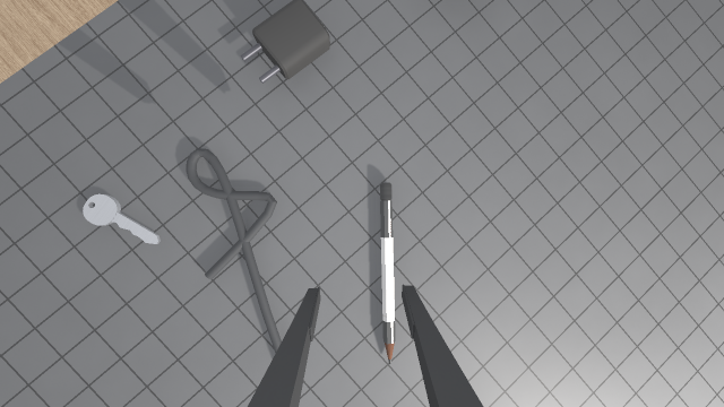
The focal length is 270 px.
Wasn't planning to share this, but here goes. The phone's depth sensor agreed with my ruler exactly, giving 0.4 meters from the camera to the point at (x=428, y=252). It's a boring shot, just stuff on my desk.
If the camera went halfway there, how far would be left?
That would be 0.2 meters.
